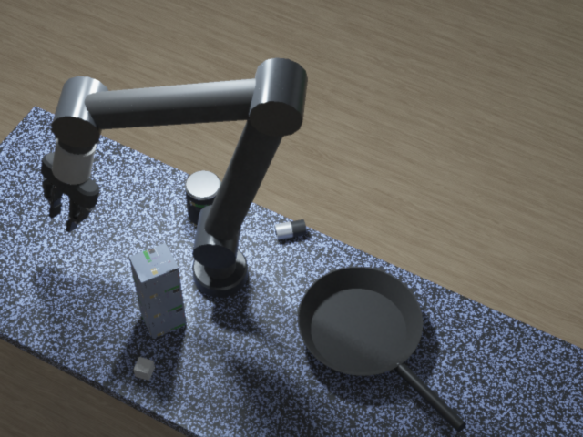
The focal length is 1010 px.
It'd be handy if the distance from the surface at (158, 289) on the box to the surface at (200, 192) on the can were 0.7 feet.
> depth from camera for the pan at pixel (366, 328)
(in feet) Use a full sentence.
Seen from the camera, the pan at pixel (366, 328) lies at a depth of 6.5 feet.
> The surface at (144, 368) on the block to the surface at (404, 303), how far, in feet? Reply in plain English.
Straight-line distance, the surface at (144, 368) on the block to the surface at (404, 303): 1.7 feet.
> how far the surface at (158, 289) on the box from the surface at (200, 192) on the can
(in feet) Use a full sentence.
The segment joining the surface at (158, 289) on the box and the surface at (200, 192) on the can has a length of 0.9 feet.
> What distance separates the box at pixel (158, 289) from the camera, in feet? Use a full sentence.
The depth of the box at pixel (158, 289) is 6 feet.
